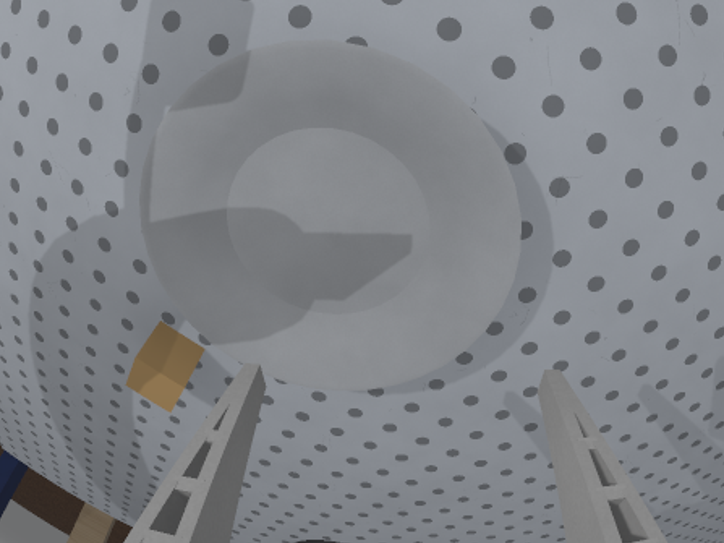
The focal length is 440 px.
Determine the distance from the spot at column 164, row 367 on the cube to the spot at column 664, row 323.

27.1 cm

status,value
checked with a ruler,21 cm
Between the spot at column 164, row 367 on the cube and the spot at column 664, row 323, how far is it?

21 cm

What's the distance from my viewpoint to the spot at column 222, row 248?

15 cm

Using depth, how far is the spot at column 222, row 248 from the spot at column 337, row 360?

6 cm

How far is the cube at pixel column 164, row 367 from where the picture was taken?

16.6 cm

